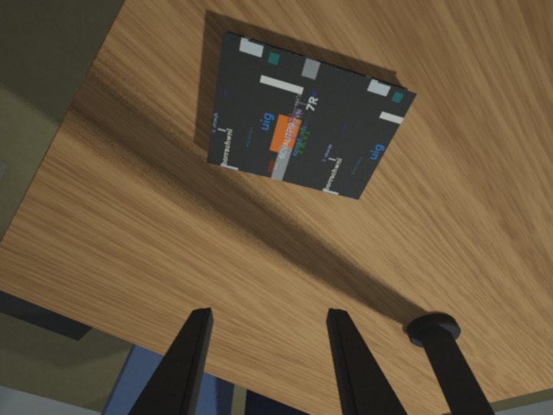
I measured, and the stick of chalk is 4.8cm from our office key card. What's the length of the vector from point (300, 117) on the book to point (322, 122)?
2.2cm
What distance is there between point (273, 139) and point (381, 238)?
21.7cm
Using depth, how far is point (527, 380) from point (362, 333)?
47.5cm
